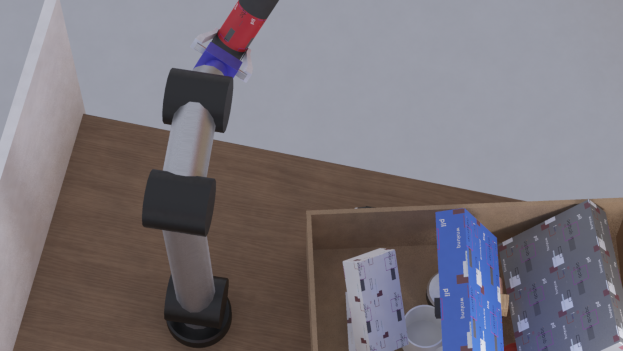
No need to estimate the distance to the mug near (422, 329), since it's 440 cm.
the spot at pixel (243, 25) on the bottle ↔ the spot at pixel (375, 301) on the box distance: 66 cm
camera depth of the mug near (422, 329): 440 cm
